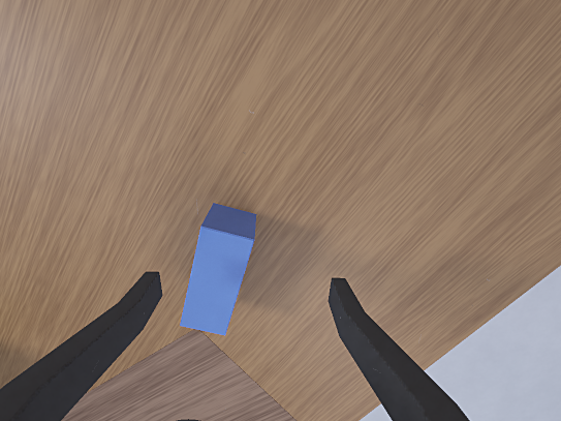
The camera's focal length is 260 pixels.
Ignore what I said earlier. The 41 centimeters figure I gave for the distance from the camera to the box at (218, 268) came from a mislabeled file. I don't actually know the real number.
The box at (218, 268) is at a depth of 18.3 centimeters.
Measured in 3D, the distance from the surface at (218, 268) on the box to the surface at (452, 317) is 24.2 centimeters.
